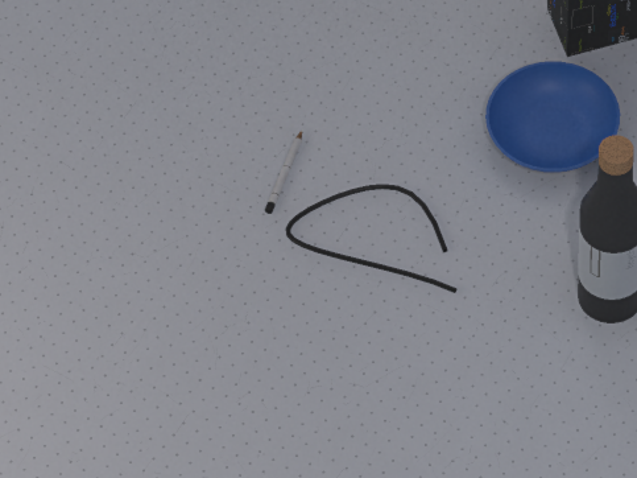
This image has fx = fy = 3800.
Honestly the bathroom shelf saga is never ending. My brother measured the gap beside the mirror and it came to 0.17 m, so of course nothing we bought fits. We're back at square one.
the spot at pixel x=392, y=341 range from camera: 3.42 m.
